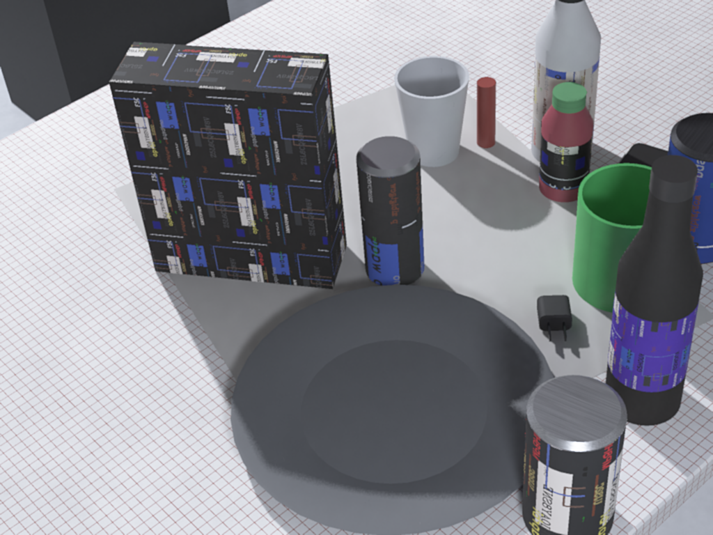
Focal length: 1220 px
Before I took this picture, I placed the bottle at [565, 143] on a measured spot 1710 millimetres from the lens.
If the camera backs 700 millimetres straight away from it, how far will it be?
2410 millimetres.
